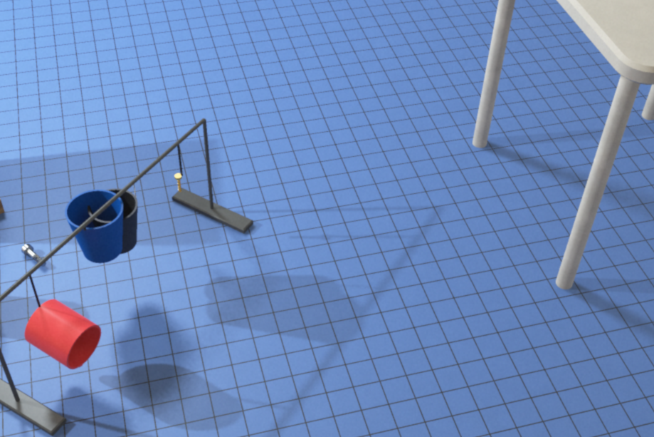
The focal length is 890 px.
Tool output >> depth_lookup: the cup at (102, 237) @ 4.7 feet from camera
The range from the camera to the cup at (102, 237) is 4.7 feet.
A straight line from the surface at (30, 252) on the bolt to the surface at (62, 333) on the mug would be 1.1 feet long.
